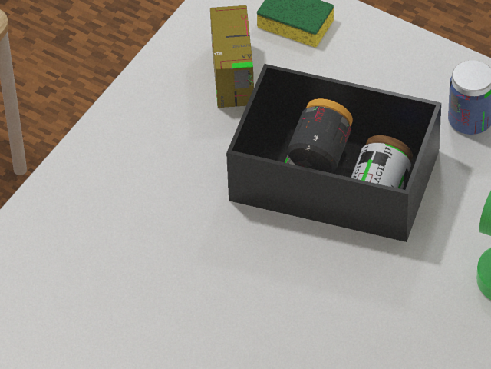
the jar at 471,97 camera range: 4.27 metres.
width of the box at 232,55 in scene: 0.06 metres.
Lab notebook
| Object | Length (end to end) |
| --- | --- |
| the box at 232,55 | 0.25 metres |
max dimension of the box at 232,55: 0.25 metres.
